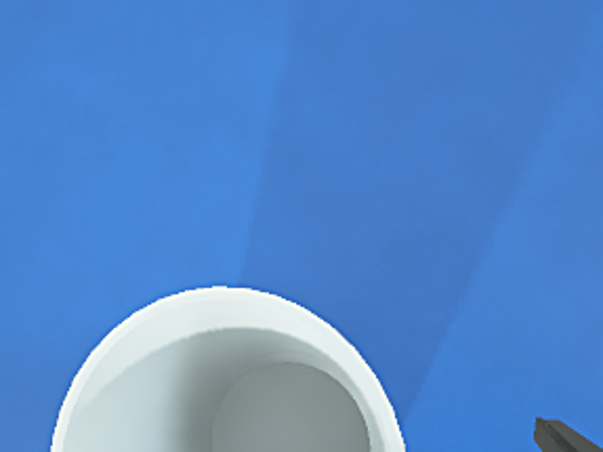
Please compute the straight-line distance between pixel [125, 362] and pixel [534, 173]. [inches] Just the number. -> 6.1
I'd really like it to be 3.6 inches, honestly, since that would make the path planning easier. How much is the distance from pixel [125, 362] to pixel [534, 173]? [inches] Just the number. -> 6.1
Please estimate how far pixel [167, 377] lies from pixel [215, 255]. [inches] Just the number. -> 2.7
